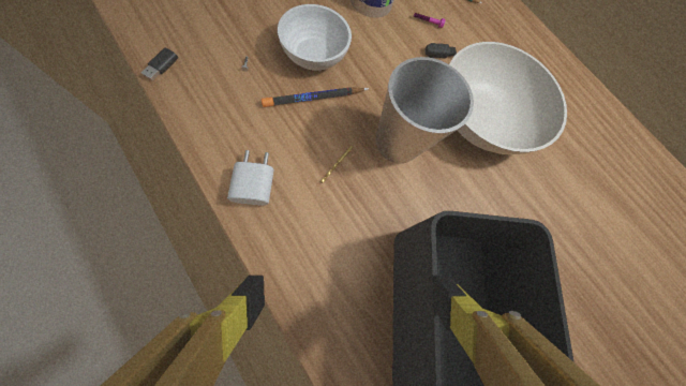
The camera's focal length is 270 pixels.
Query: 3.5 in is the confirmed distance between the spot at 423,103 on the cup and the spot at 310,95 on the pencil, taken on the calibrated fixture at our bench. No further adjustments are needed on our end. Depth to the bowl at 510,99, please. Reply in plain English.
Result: The z-distance from the camera to the bowl at 510,99 is 9.7 in.
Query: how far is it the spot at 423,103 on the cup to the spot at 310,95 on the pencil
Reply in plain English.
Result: Between the spot at 423,103 on the cup and the spot at 310,95 on the pencil, the distance is 3.5 in.
